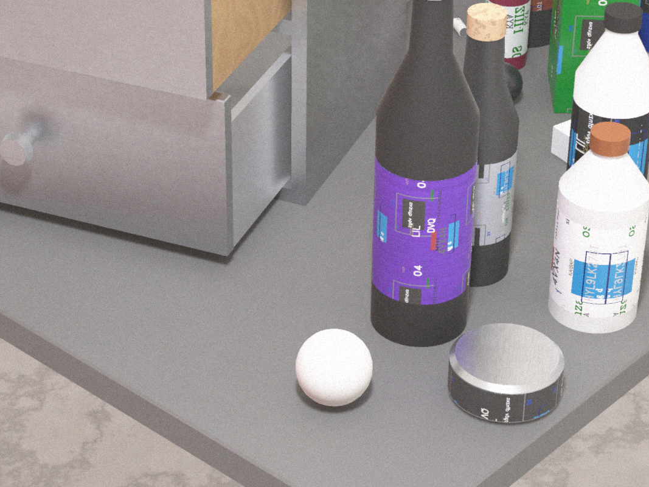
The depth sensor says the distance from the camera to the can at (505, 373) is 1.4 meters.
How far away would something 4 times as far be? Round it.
That would be 5.6 meters.
